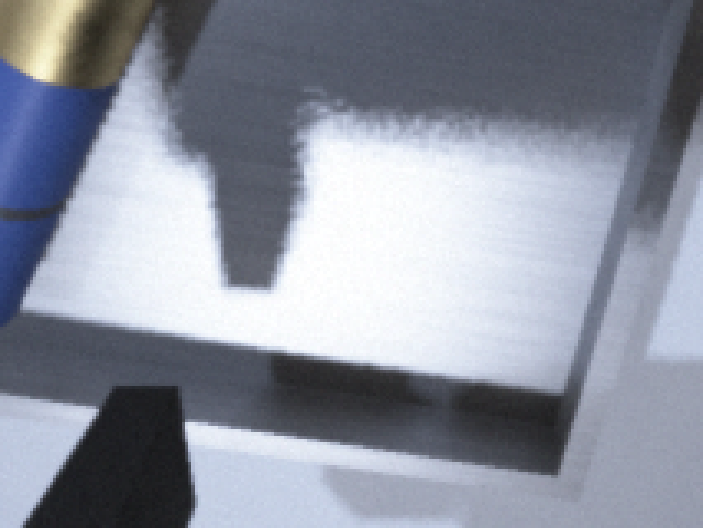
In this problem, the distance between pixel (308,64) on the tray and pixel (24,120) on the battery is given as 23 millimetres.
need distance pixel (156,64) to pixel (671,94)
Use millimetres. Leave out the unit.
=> 45
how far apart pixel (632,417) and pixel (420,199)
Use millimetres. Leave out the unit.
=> 36
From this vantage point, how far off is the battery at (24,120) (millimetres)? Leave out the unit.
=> 80
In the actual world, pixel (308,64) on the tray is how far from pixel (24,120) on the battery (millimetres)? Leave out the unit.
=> 23
